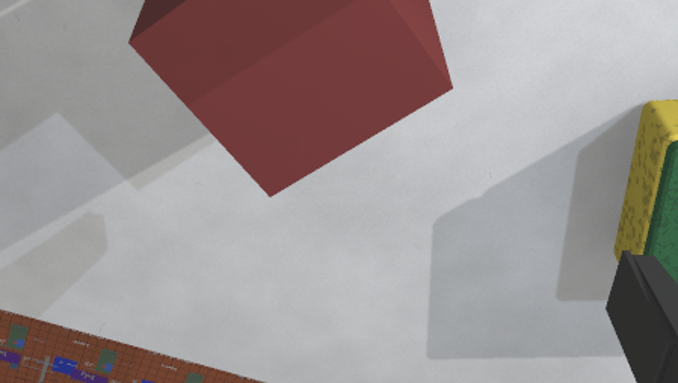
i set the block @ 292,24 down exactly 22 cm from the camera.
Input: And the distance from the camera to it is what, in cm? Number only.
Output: 22
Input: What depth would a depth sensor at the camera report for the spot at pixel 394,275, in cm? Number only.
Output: 34.7
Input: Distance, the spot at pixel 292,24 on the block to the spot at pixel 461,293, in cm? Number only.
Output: 16.7
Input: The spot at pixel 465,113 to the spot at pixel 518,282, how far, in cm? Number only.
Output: 8.1
